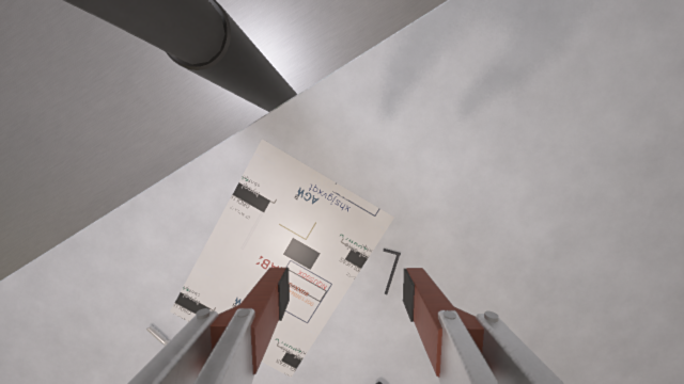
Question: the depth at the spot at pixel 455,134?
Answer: About 341 millimetres

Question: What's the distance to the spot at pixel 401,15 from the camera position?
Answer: About 933 millimetres

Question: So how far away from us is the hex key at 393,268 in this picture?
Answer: About 366 millimetres

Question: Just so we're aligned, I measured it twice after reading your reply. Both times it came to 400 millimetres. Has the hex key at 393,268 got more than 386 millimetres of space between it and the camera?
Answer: Yes

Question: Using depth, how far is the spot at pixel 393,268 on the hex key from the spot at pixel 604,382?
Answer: About 399 millimetres

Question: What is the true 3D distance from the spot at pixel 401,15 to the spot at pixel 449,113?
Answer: About 878 millimetres

